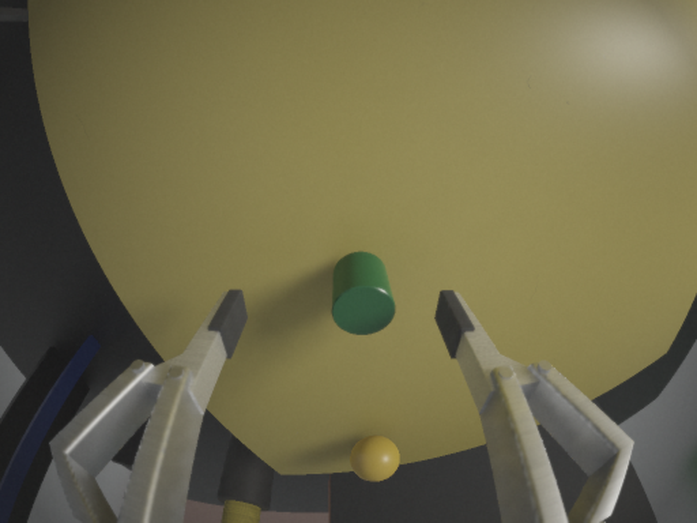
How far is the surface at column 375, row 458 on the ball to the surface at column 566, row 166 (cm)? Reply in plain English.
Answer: A straight line from the surface at column 375, row 458 on the ball to the surface at column 566, row 166 would be 24 cm long.
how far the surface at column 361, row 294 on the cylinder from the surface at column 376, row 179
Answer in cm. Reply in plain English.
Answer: Between the surface at column 361, row 294 on the cylinder and the surface at column 376, row 179, the distance is 5 cm.
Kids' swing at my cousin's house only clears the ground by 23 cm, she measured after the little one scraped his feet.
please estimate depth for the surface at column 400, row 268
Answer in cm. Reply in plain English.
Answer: The surface at column 400, row 268 is at a depth of 14 cm.
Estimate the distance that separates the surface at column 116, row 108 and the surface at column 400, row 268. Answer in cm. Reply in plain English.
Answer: The distance from the surface at column 116, row 108 to the surface at column 400, row 268 is 16 cm.
